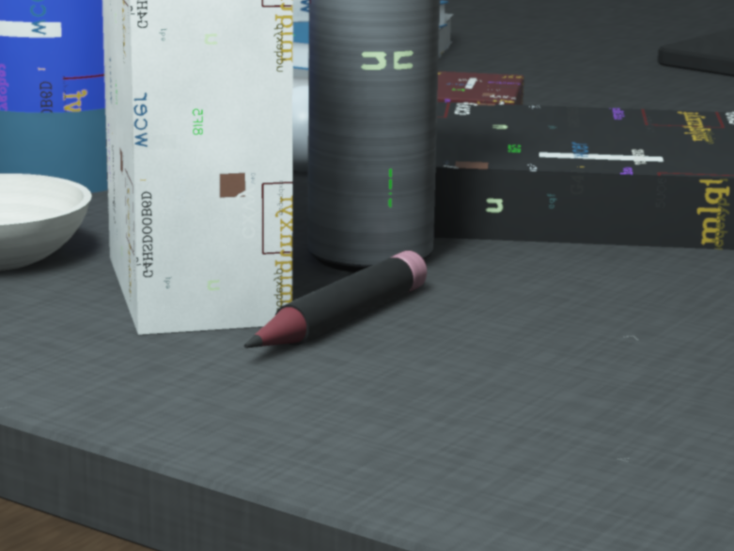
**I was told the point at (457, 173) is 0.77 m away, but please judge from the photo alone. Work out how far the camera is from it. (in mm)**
778

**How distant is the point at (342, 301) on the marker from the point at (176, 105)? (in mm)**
95

